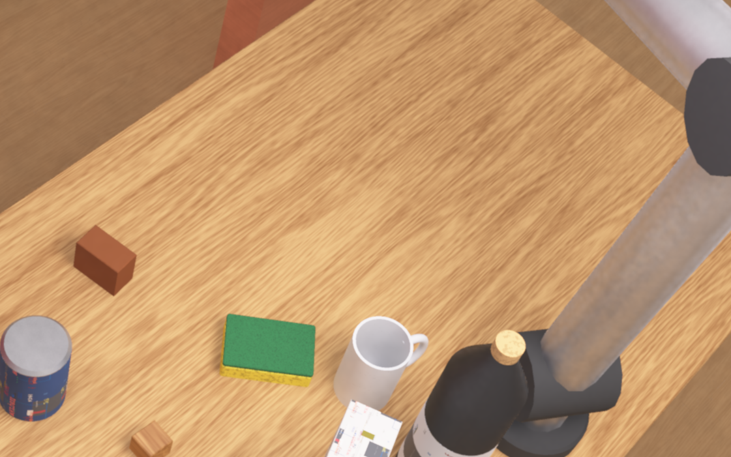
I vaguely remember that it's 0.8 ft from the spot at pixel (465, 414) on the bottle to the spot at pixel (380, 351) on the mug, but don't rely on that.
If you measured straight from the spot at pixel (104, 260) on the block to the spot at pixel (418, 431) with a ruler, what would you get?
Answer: 1.4 ft
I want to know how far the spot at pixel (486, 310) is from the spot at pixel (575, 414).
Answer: 0.7 ft
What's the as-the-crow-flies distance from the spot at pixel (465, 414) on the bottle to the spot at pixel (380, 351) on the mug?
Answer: 0.9 ft
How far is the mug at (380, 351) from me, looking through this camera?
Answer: 5.5 ft
